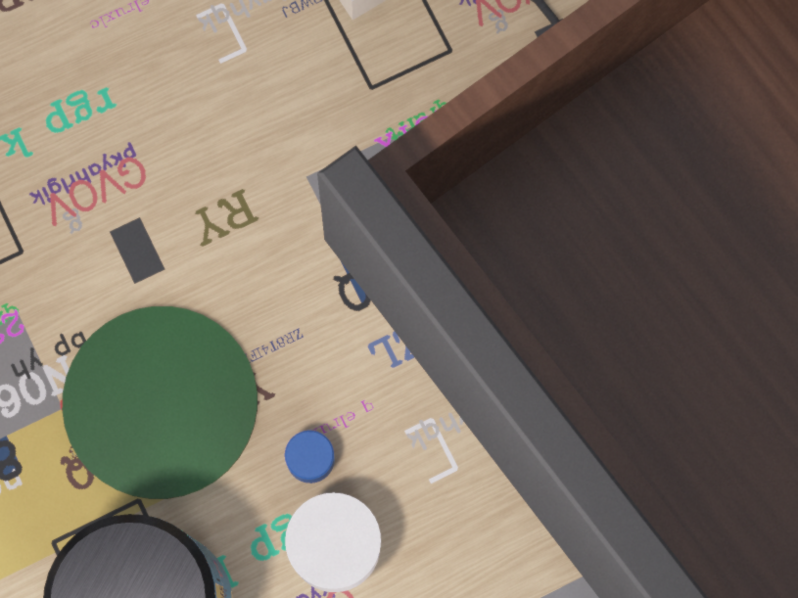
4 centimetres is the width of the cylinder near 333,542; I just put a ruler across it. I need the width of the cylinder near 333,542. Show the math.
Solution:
True size = 4.0 cm (your figure)
No estimate is needed, so the answer is 4.0 cm.
